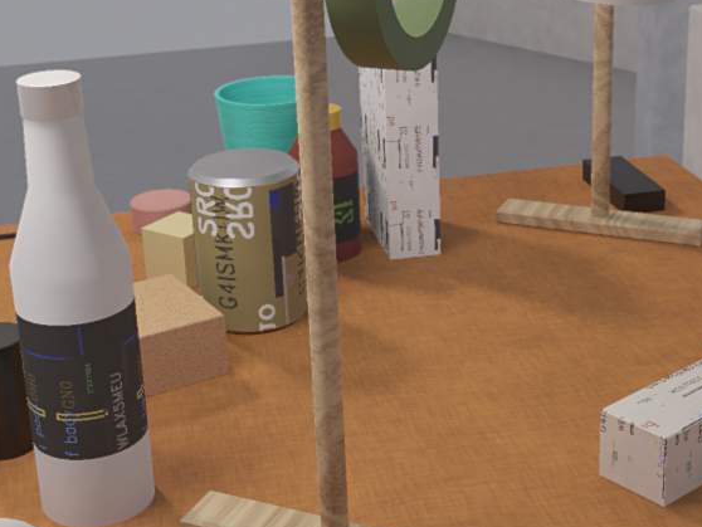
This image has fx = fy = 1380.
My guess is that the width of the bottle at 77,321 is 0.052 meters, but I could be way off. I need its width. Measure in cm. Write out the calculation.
Distance from the camera ≈ 68.3 cm
Endpoints: (15, 305), (134, 292)
Size in the image = √((134 − 15)² + (305 − 292)²) = 120 px
Actual size = distance from the camera × size in the image / focal length = 68.3 × 120 / 1380 = 5.9 cm
